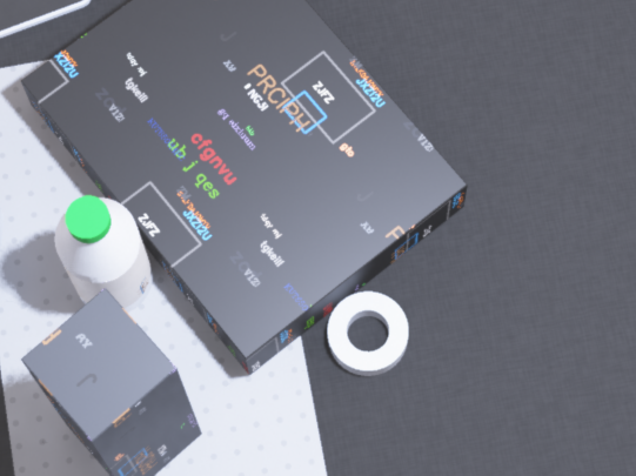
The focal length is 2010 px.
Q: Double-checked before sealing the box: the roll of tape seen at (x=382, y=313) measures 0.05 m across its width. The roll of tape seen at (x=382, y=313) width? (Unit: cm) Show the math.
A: Actual size = 5.0 cm (given)
There's nothing to calculate: the width is 5.0 cm.
